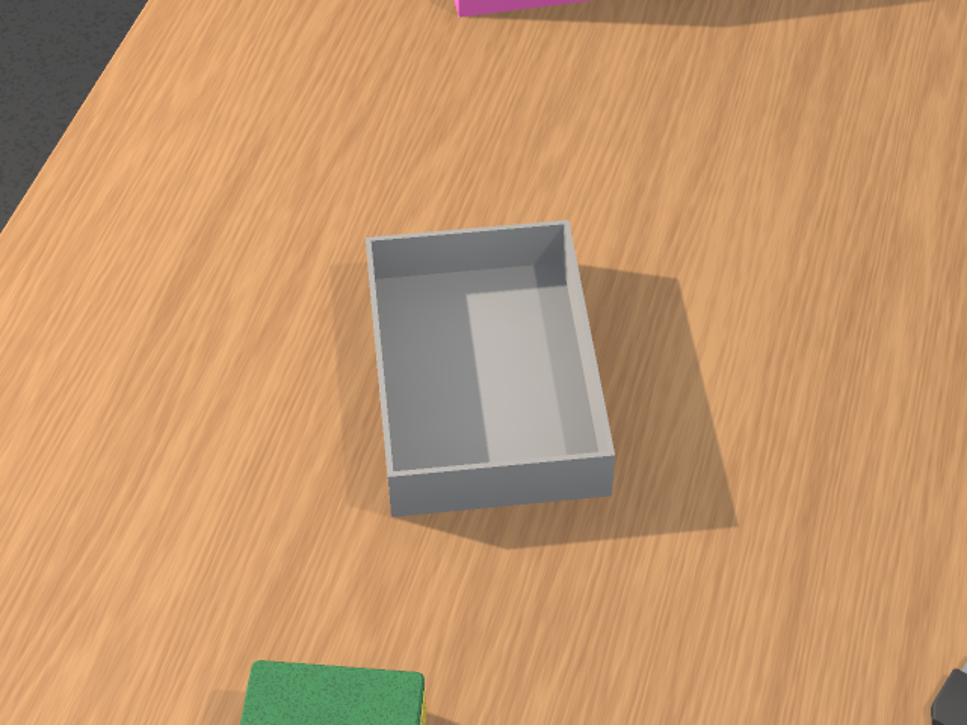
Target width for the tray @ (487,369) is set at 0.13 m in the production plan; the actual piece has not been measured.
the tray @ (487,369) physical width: 0.1 m.
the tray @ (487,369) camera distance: 0.79 m.
